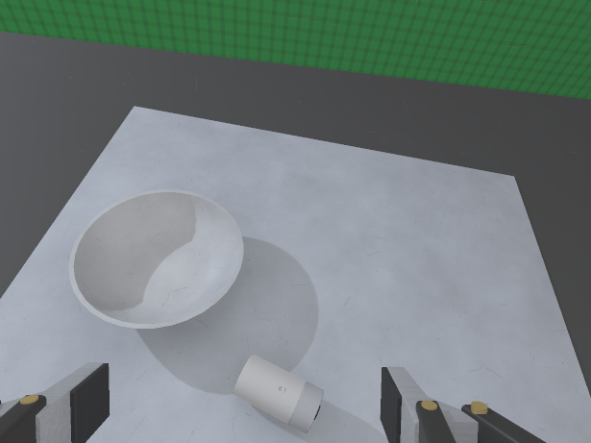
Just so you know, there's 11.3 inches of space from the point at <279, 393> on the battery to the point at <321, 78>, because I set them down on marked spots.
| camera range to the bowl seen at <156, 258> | 8.1 inches. |
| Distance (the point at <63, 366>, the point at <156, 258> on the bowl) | 2.6 inches. |
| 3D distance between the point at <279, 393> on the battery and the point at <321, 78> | 11.3 inches. |
